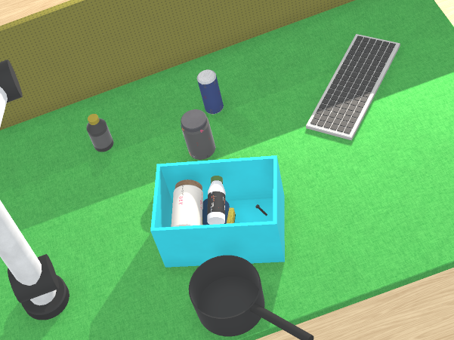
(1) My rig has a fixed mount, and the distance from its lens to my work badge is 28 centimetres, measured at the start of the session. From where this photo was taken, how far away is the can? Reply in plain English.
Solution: Depth: 250 centimetres.
